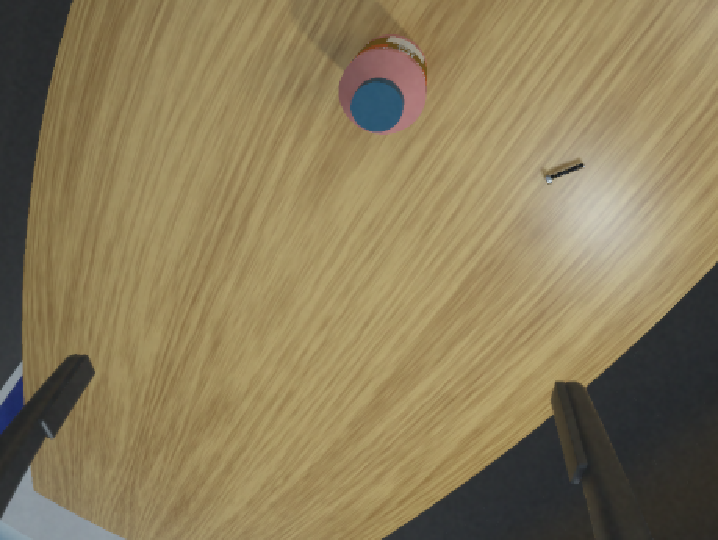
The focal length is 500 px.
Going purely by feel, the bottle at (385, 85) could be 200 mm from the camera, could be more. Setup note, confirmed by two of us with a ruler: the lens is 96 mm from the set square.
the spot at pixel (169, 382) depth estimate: 615 mm
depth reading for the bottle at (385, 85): 266 mm
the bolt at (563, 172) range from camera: 390 mm
